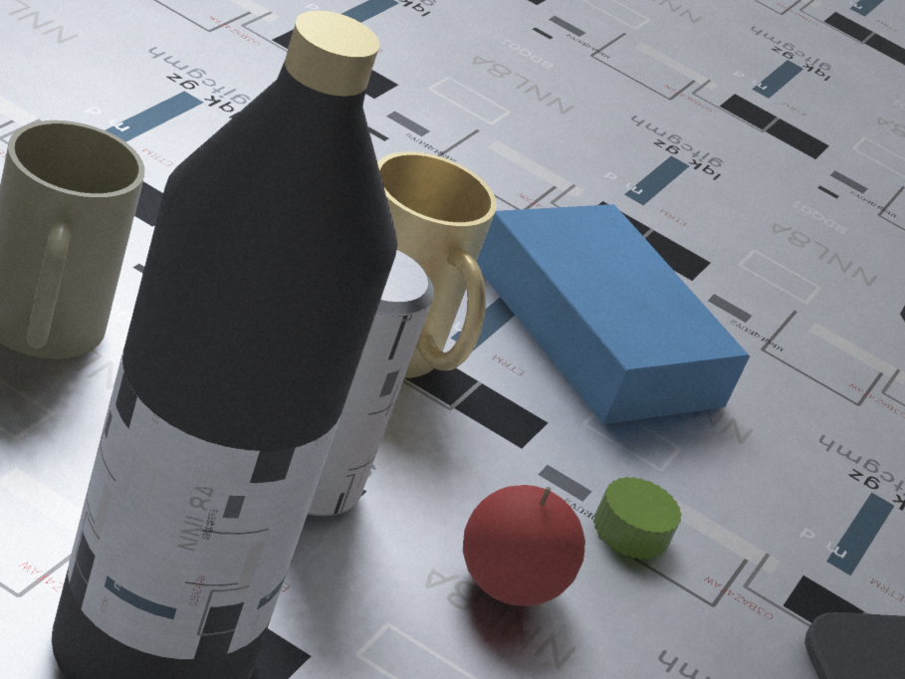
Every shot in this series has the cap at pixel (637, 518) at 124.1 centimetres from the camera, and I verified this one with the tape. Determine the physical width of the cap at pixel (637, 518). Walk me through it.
Depth ≈ 124.1 cm (given)
Edge pixels: (601, 500), (672, 535)
Span in the image = √((672 − 601)² + (535 − 500)²) = 79 px
Focal length ≈ 1940 px
Physical span = depth × span in the image / focal length = 124.1 × 79 / 1940 = 5.1 cm
